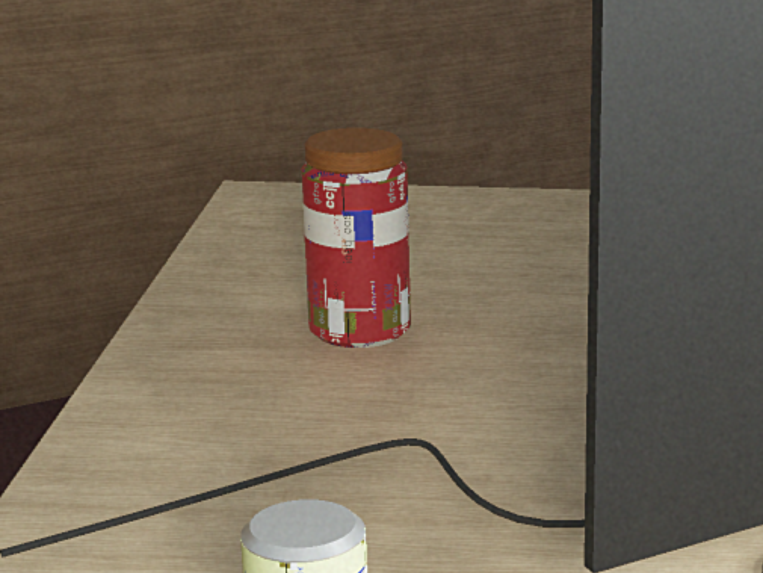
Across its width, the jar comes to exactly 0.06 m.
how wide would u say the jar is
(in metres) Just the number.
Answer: 0.06
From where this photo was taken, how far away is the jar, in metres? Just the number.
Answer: 1.11
